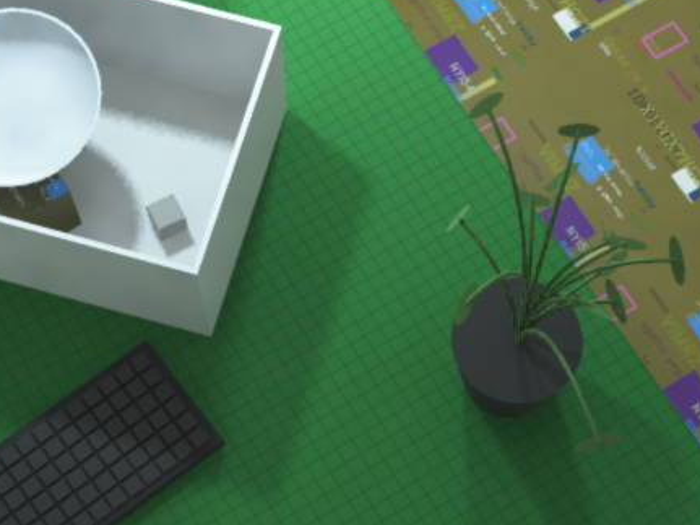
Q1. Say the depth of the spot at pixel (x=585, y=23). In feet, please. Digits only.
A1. 8.3

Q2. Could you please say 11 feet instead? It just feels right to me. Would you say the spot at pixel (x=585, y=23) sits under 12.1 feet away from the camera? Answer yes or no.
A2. Yes

